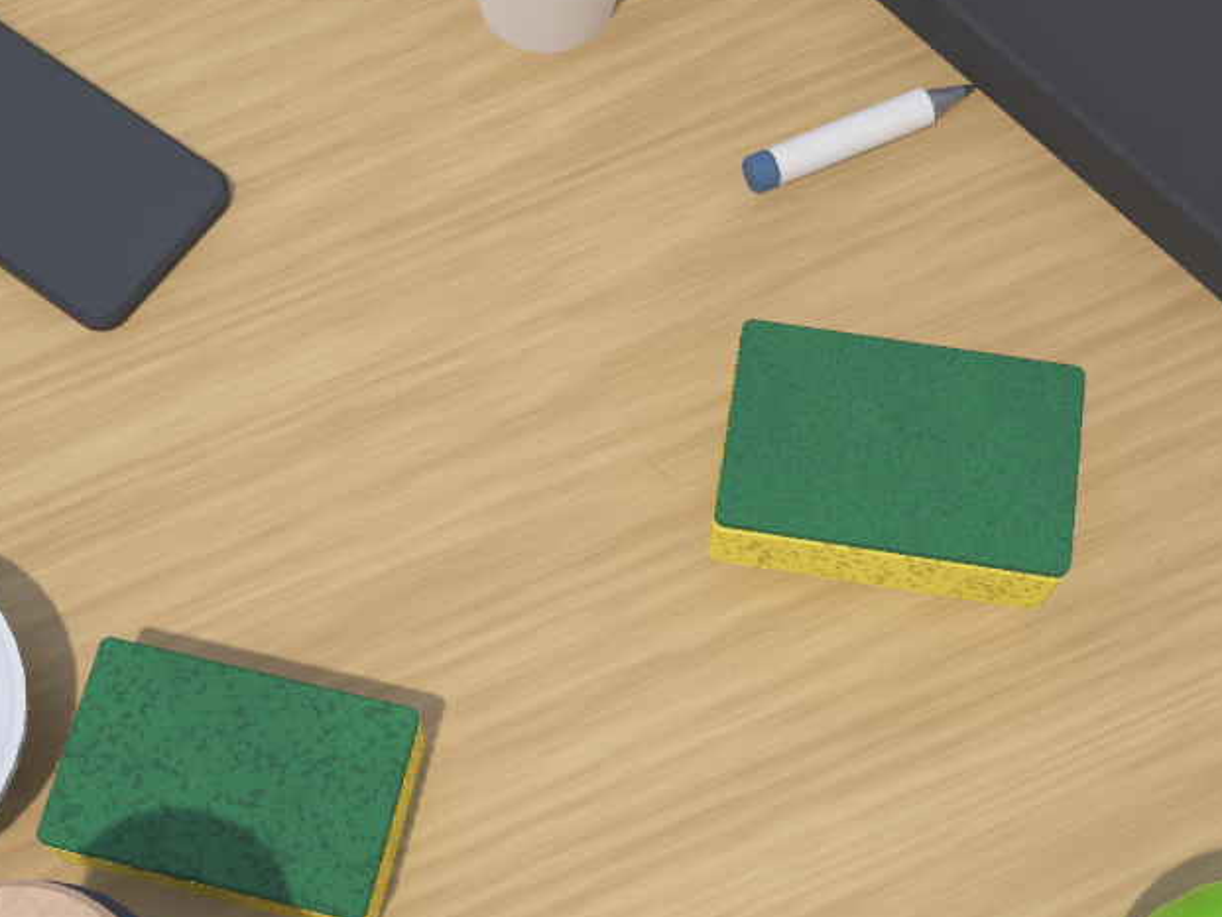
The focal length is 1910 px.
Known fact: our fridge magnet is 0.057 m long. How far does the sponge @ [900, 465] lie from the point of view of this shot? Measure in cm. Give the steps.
Actual span ≈ 10.8 cm
Edge pixels: (723, 438), (1075, 490)
Span in pixels = √((1075 − 723)² + (490 − 438)²) = 356 px
Depth = focal length × actual span / span in pixels = 1910 × 10.8 / 356 = 57.9 cm
